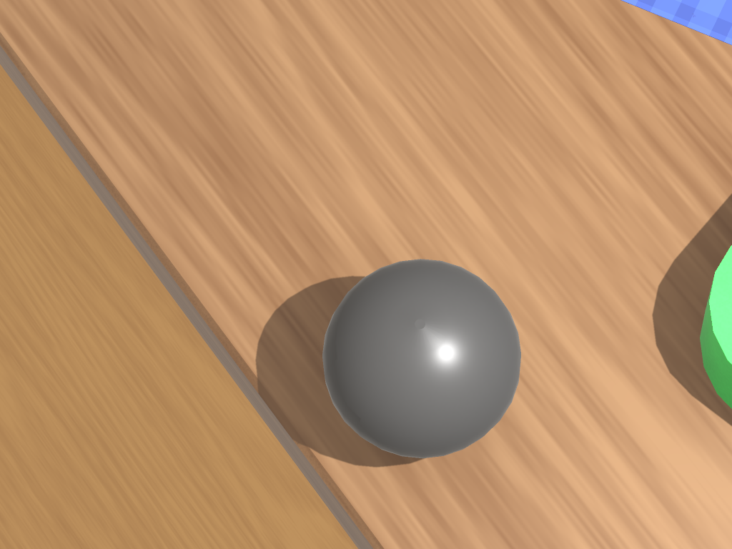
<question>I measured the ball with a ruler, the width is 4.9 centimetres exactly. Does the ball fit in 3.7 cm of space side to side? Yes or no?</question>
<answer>No.</answer>
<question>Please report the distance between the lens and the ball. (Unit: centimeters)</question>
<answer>59.2 cm.</answer>
